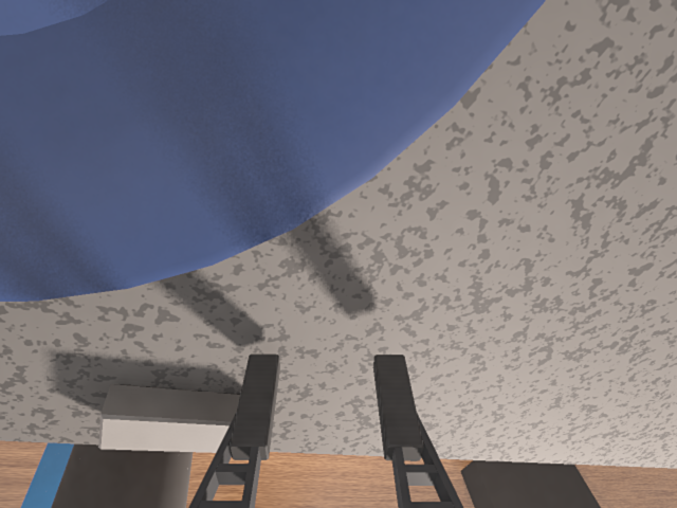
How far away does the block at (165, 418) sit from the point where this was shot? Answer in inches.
5.2 inches.
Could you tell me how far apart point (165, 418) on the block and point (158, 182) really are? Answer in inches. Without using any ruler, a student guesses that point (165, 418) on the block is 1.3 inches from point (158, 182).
3.7 inches.
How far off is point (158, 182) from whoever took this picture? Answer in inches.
3.1 inches.
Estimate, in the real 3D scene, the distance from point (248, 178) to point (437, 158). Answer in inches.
2 inches.
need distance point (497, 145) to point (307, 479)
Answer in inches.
88.8 inches.
